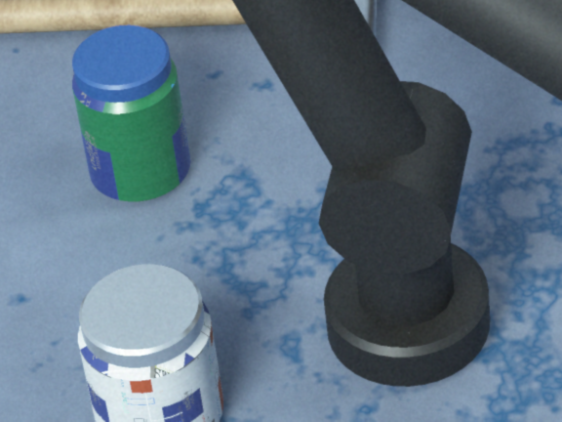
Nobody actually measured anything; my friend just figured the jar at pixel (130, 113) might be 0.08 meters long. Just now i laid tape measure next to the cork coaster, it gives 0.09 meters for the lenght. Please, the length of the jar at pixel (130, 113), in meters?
0.12
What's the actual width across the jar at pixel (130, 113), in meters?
0.07
